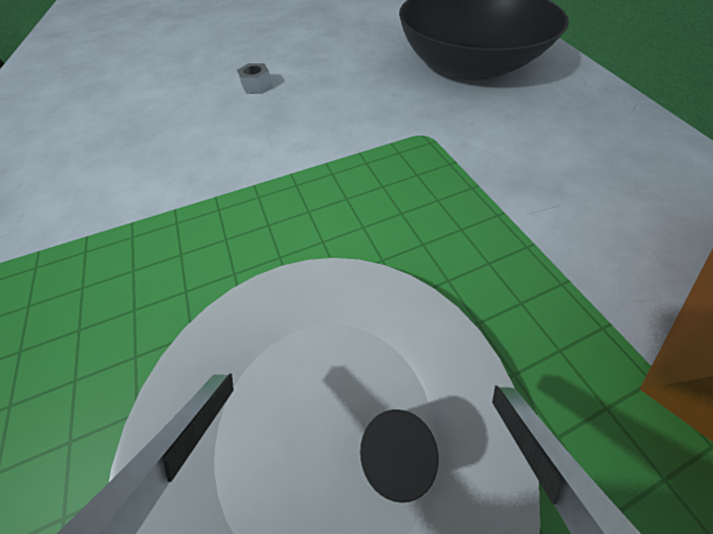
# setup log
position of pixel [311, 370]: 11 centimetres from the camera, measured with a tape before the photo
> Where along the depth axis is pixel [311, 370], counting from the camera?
11 centimetres.
